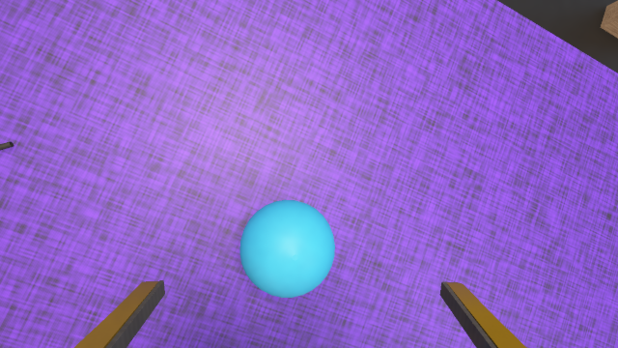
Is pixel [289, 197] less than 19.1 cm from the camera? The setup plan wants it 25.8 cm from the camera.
no
